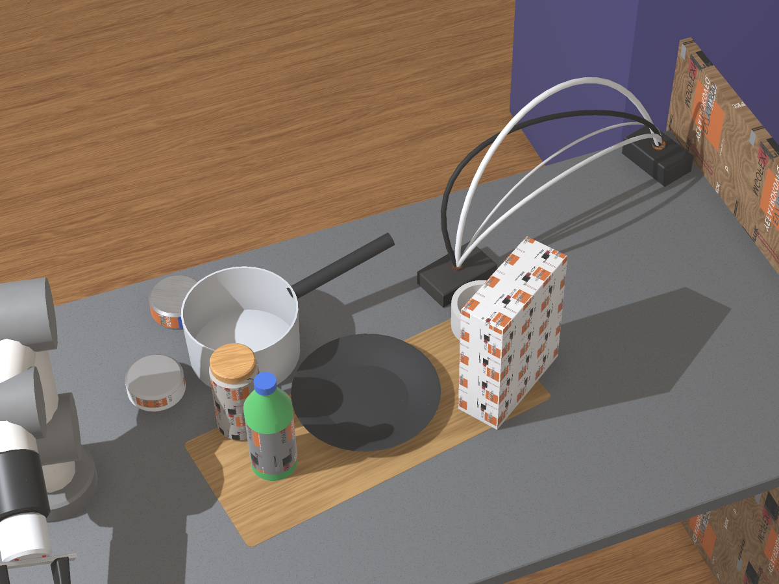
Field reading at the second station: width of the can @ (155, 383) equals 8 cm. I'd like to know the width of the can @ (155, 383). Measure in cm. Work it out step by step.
Physical span ~ 8.0 cm, as given
So the width is 8.0 cm.
